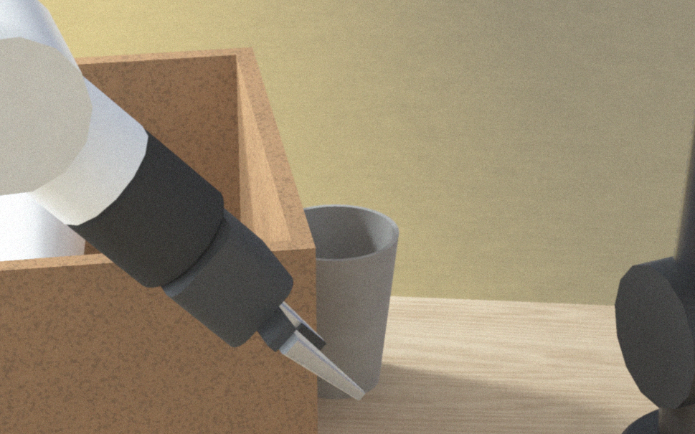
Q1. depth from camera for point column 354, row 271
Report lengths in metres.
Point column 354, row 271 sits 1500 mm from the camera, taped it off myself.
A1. 1.5

